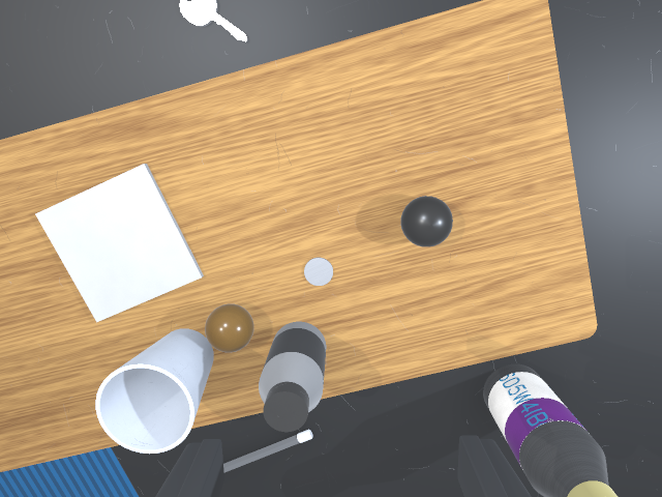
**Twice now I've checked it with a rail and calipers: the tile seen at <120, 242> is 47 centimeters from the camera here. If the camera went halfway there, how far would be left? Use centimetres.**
23.5 centimeters.

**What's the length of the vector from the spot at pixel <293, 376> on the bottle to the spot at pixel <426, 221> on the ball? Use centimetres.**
18 centimeters.

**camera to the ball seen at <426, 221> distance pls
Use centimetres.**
41.6 centimeters.

